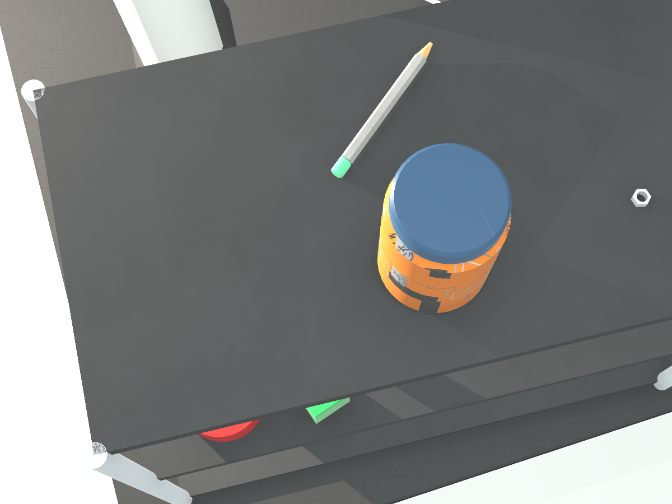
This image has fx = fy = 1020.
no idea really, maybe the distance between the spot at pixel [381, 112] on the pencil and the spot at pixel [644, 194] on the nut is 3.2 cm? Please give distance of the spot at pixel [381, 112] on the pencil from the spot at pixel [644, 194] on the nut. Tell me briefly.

Close to 16.8 cm.

